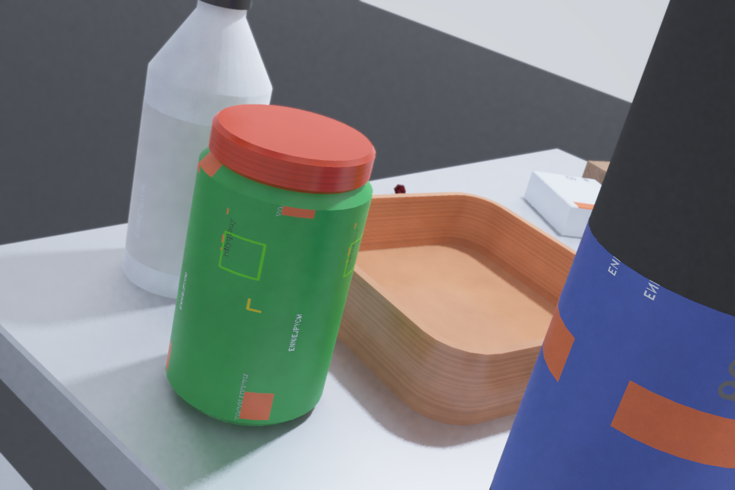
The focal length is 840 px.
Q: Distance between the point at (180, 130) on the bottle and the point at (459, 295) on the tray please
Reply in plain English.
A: My estimate is 22.3 cm.
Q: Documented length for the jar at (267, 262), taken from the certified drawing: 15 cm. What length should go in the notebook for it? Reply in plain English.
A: From what you told me, 15 cm.
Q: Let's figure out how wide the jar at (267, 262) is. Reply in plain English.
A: 7.6 cm
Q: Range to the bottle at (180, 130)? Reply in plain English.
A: The depth is 44.9 cm.
